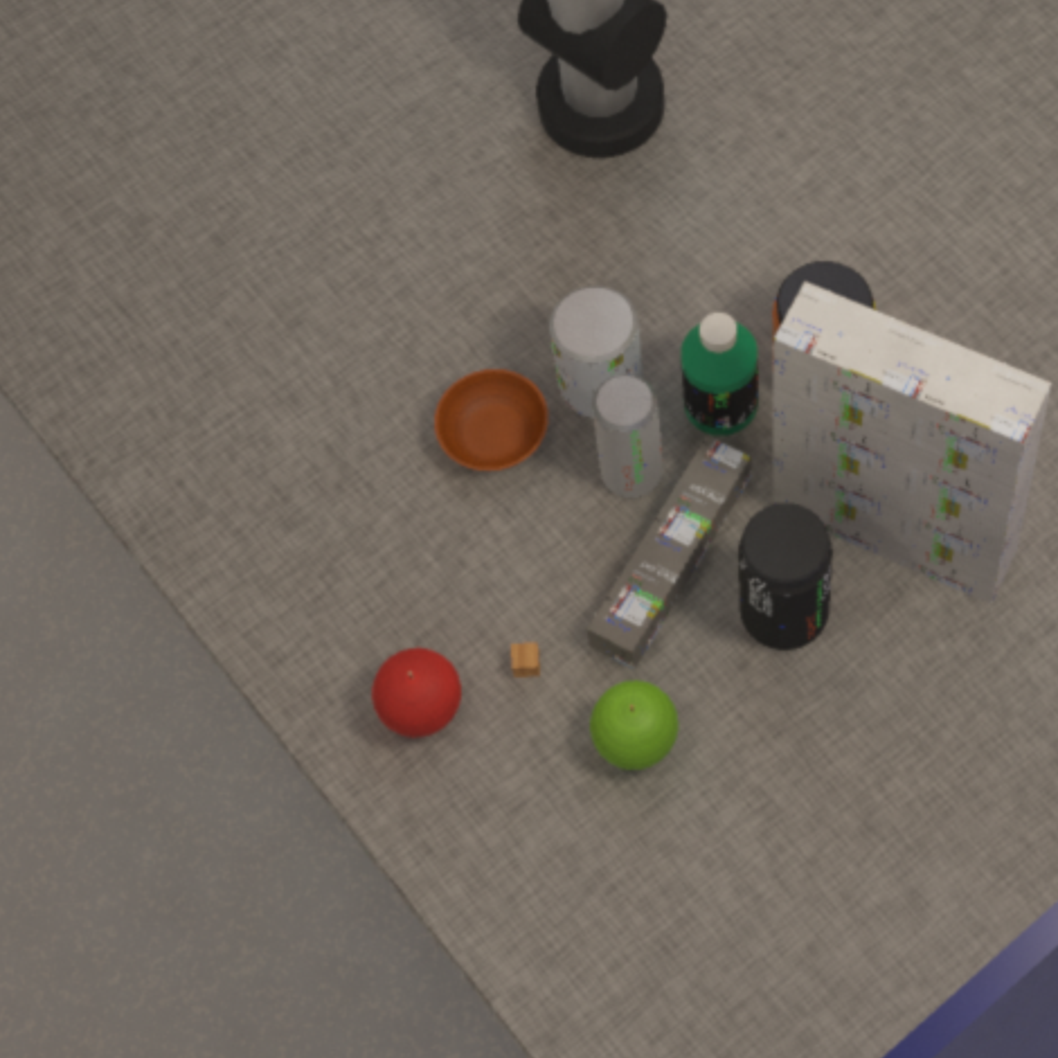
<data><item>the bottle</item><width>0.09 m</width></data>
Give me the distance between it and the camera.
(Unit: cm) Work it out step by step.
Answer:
True span = 9.0 cm (from the question)
Edge pixels: (683, 374), (757, 374)
Span in pixels = 757 - 683 = 74 px
Focal length ≈ 2500 px
Distance = focal length × true span / span in pixels = 2500 × 9.0 / 74 = 304.1 cm
